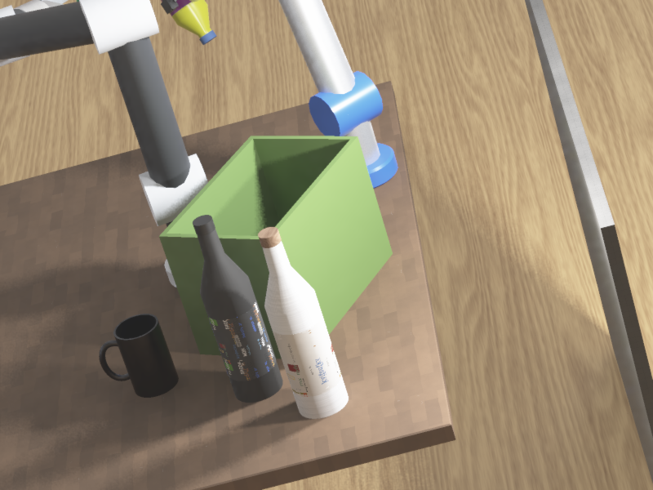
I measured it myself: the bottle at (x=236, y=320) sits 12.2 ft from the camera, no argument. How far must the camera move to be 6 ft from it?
6.2 ft
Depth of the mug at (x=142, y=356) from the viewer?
12.6 ft
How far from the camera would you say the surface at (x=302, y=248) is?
12.6 ft
